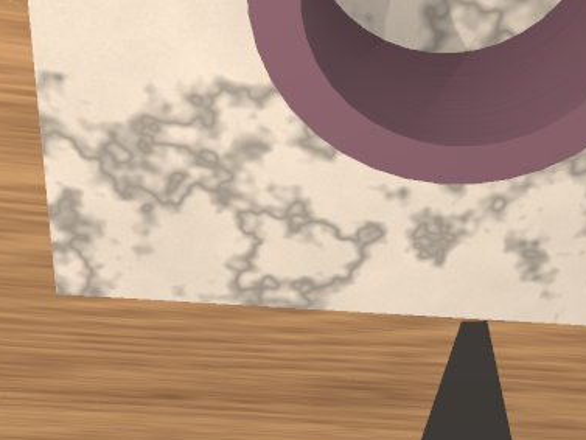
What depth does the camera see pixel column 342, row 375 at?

approx. 343 millimetres

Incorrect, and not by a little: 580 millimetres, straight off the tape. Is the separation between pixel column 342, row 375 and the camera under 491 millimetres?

no

